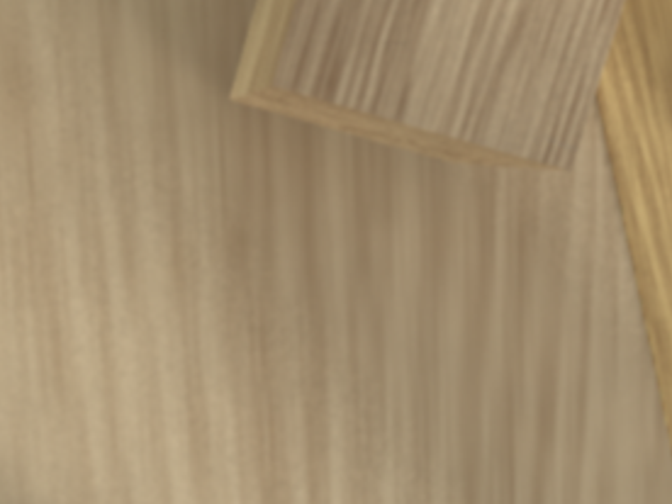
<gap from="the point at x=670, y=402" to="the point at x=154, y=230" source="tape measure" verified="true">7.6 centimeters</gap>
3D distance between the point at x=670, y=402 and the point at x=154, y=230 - 7.6 centimeters
